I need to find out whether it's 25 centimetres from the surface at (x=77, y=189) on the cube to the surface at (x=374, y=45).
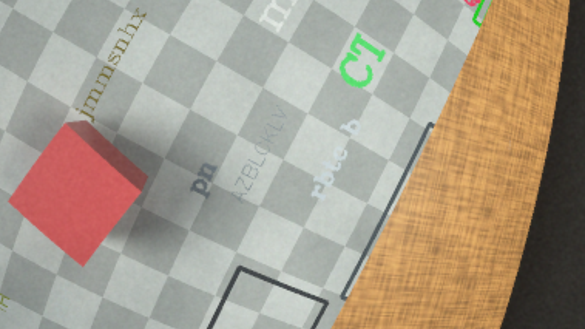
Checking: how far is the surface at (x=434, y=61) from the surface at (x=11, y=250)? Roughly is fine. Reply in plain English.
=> Looks like 27 centimetres.
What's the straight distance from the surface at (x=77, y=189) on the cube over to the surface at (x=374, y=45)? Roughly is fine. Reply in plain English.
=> Straight line: 17 centimetres.
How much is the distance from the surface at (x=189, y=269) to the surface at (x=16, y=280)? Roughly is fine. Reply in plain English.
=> About 10 centimetres.
